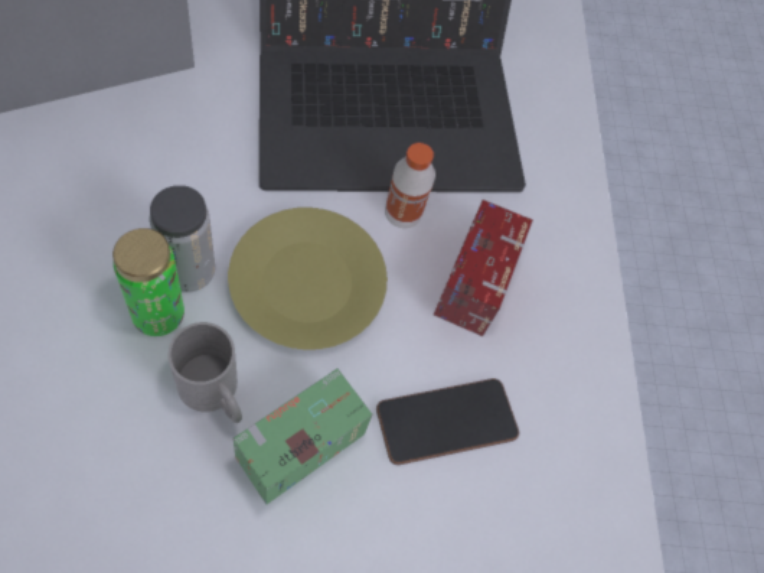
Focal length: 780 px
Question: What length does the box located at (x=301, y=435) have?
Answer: 13.4 cm.

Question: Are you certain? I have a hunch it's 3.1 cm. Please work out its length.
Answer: 13.4 cm.

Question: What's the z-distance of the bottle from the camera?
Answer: 92.1 cm.

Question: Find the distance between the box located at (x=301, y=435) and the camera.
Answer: 78.2 cm.

